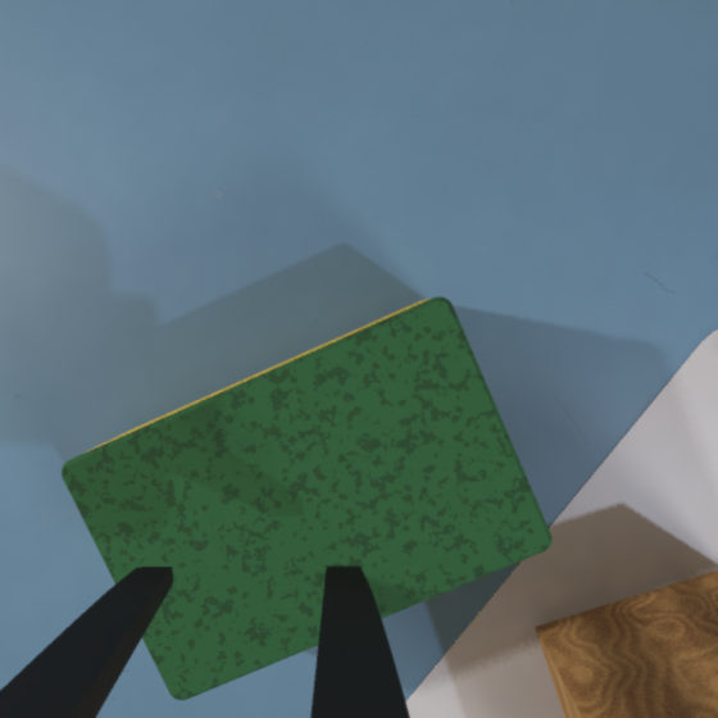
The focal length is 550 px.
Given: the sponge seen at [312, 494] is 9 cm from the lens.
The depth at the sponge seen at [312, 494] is 9 cm.
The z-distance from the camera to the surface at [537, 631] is 11.6 cm.
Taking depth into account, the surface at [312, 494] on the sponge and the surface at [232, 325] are 4.2 cm apart.
